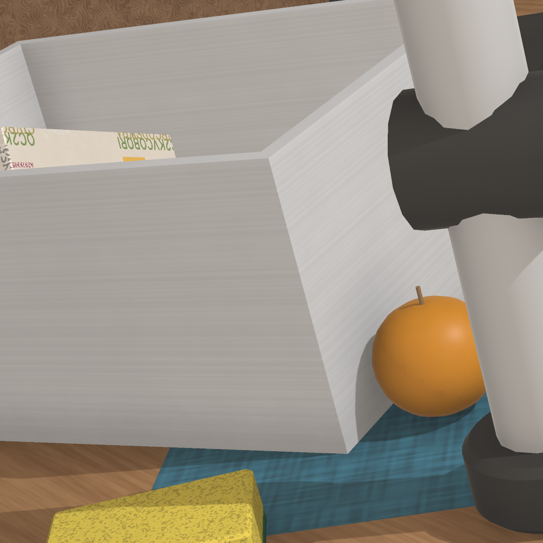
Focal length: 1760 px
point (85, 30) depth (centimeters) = 176
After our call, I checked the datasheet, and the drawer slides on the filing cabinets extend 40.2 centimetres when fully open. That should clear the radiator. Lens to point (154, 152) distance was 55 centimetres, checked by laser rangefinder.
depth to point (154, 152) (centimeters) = 55
